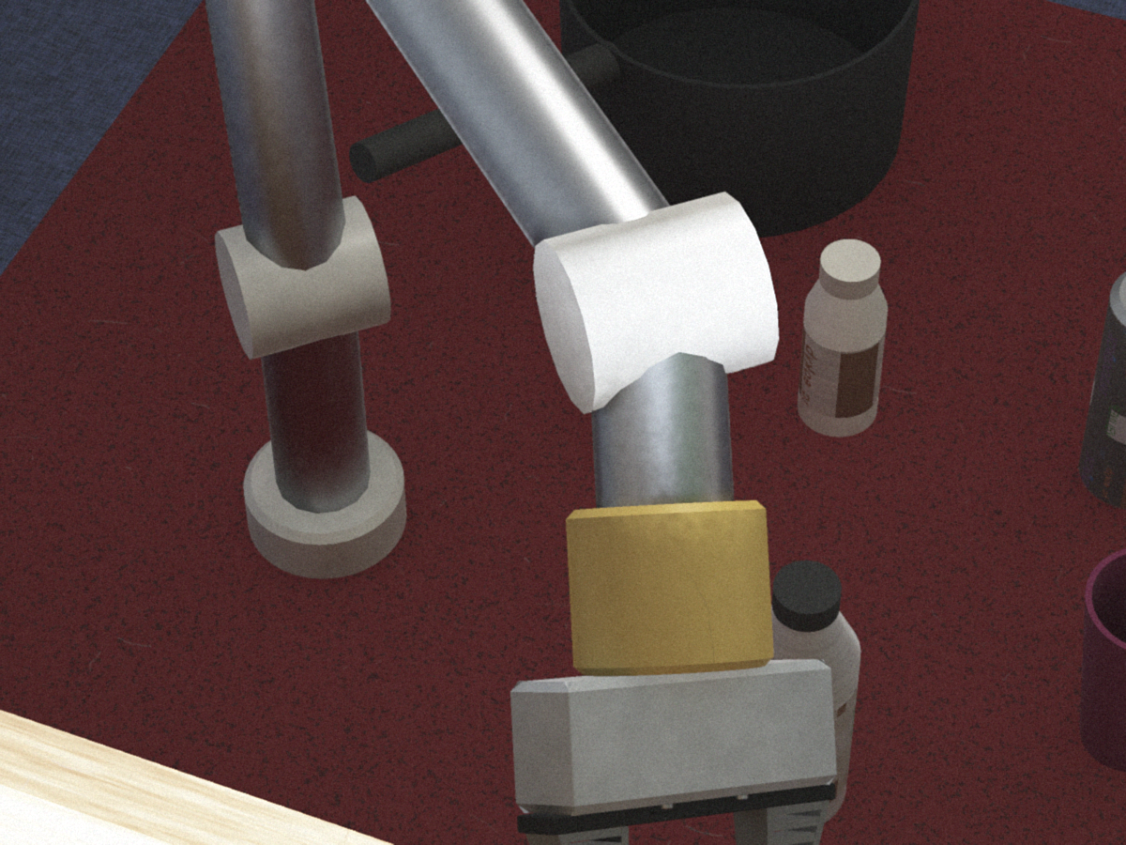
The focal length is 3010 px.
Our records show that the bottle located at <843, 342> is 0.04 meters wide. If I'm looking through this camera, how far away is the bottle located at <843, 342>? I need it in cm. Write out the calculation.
Physical span = 4.0 cm, as given
Opposite edges: (802, 334), (884, 341)
Span in pixels = √((884 - 802)² + (341 - 334)²) = 82 px
Distance from the camera = focal length × physical span / span in pixels = 3010 × 4.0 / 82 = 146.8 cm
